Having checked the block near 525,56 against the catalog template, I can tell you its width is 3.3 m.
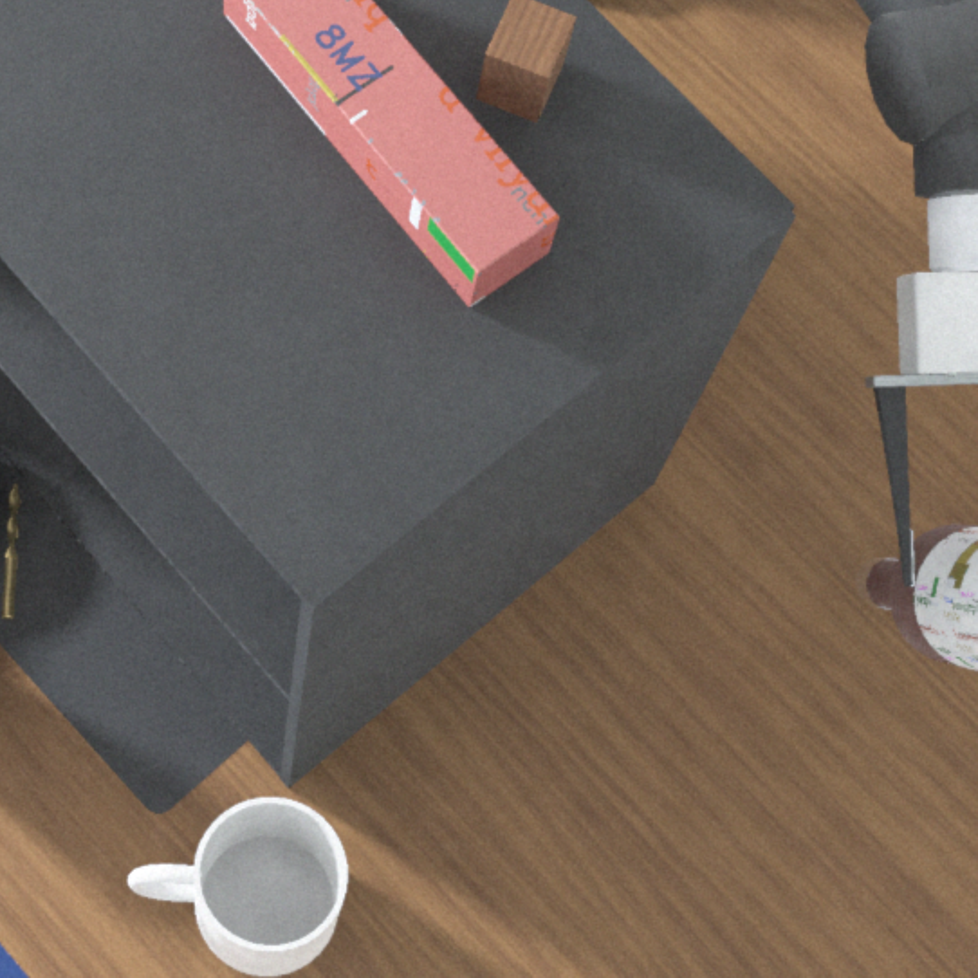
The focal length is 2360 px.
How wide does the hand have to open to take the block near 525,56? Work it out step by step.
3.3 m can't be right, so I'll go by the picture.
Distance from the camera ~ 107.0 cm
Endpoints: (491, 44), (558, 71)
Span in the image = sqrt((558 - 491)**2 + (71 - 44)**2) = 72 px
True span = distance from the camera * span in the image / focal length = 107.0 * 72 / 2360 = 3.3 cm
